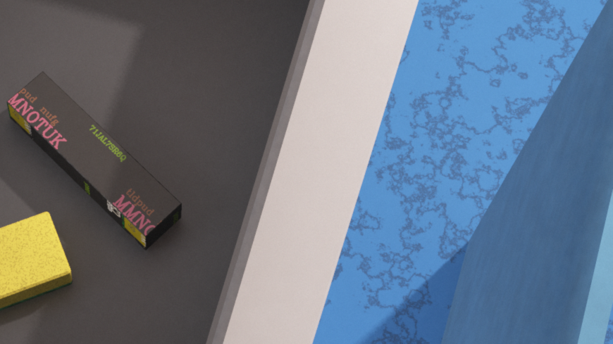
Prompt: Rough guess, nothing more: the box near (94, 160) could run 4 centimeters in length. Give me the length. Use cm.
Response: Maybe 19 centimeters.

